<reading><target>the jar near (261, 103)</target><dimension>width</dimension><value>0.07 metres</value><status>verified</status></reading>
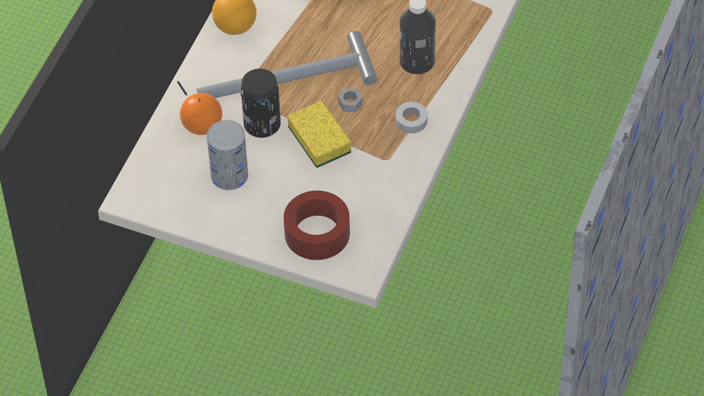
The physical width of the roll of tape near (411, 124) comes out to 0.06 metres.
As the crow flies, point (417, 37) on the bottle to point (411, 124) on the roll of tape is 0.17 metres.
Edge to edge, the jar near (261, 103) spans 0.07 metres.
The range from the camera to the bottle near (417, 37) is 4.55 metres.
